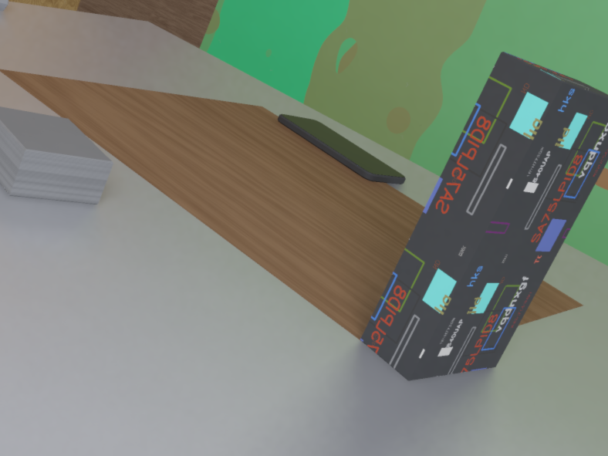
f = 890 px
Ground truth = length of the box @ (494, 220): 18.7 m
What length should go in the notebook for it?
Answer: Roughly 18.7 cm. The 18.7 m figure must have the wrong number or unit.
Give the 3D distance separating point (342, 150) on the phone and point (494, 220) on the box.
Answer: 47 cm
